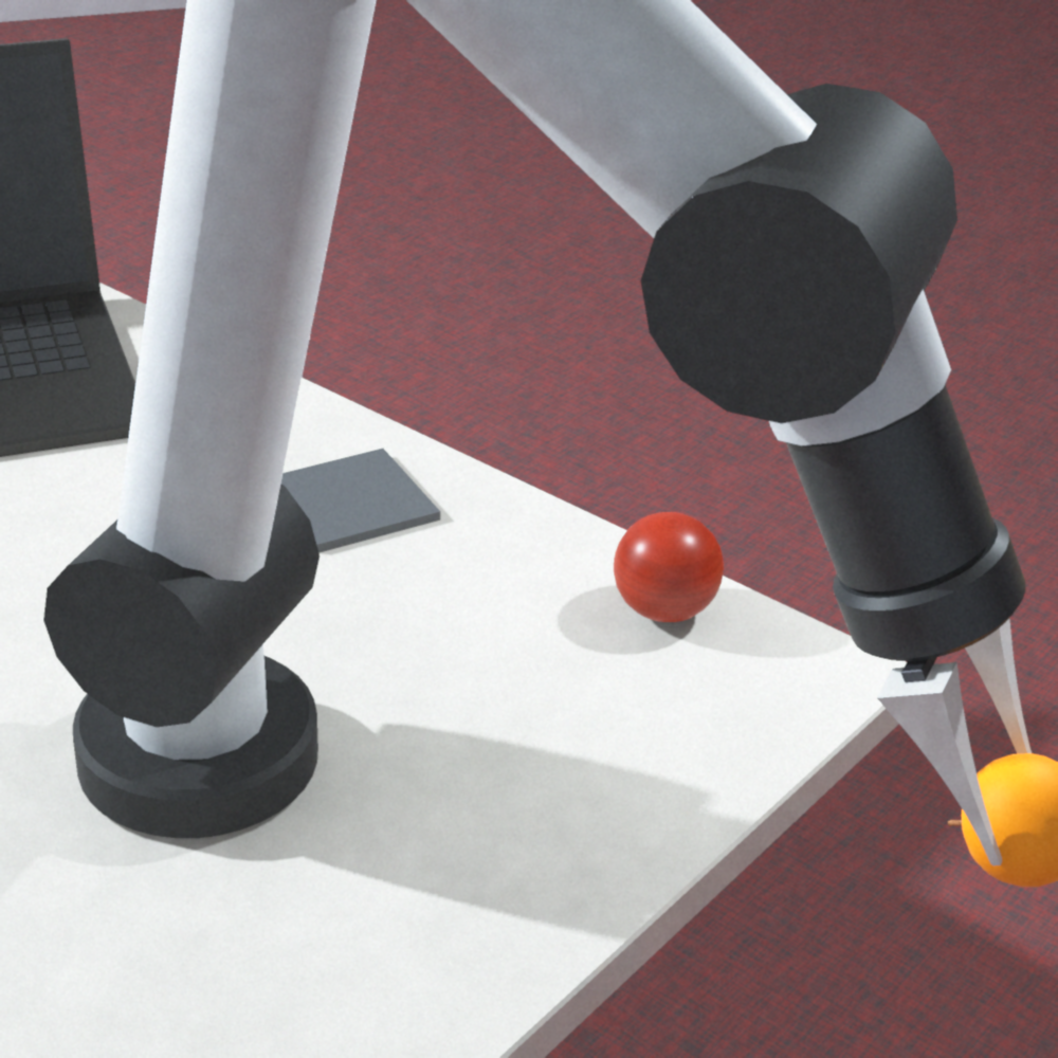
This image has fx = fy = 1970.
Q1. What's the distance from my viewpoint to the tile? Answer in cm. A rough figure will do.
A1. ~133cm

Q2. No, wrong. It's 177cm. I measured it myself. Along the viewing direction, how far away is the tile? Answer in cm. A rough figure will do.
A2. 177cm

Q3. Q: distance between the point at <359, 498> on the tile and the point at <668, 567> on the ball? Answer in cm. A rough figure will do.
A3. ~33cm

